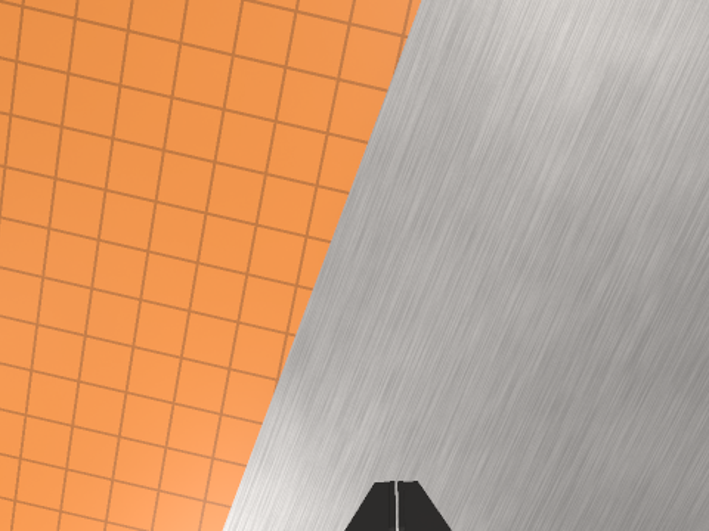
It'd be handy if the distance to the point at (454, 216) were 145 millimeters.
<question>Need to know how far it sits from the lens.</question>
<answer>Around 162 millimeters.</answer>
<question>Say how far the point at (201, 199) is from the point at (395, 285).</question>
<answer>Around 67 millimeters.</answer>
